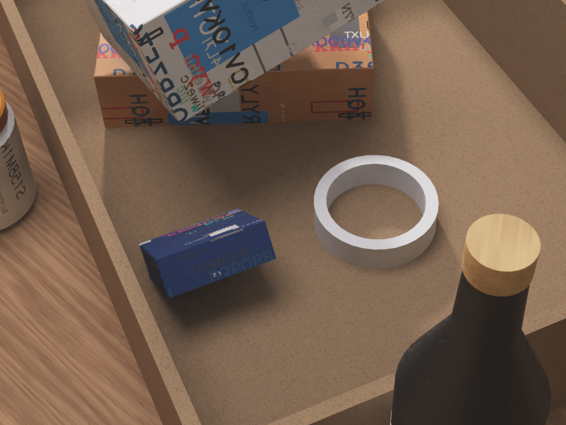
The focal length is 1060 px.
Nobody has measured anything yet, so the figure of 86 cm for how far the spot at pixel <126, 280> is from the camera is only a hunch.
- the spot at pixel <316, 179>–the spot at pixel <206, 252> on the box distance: 15.7 cm
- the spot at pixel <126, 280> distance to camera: 65 cm
